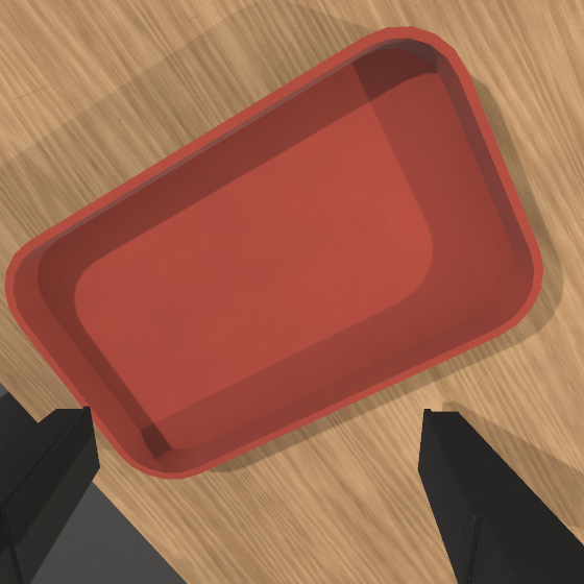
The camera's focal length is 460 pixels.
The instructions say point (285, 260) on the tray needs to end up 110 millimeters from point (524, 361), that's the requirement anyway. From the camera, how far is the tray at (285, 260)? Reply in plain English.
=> 235 millimeters or so.
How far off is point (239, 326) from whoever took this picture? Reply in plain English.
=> 247 millimeters, roughly.
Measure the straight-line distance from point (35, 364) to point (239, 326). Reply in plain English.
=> About 121 millimeters, straight-line.
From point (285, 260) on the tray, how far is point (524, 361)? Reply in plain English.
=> Close to 143 millimeters.
